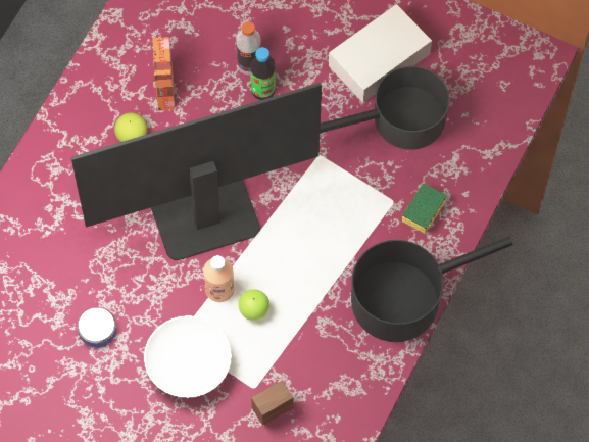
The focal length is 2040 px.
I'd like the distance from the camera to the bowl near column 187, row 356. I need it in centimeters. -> 447 centimeters
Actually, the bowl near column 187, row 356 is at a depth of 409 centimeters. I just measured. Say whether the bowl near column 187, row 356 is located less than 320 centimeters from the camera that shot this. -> no
